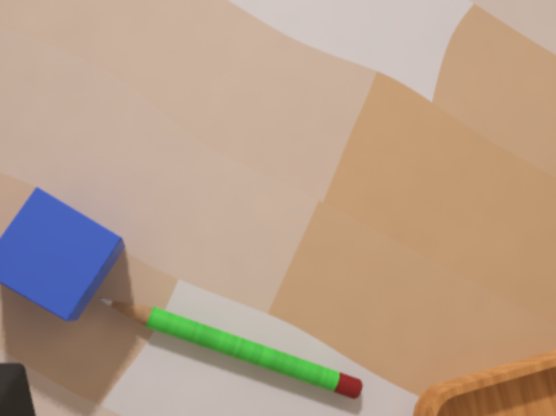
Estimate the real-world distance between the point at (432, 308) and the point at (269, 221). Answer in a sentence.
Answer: That's roughly 7.6 cm.
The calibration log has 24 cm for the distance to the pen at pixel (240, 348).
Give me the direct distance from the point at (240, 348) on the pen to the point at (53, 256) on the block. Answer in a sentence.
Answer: It comes to 7.3 cm.
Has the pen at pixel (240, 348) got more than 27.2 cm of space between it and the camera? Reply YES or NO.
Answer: NO
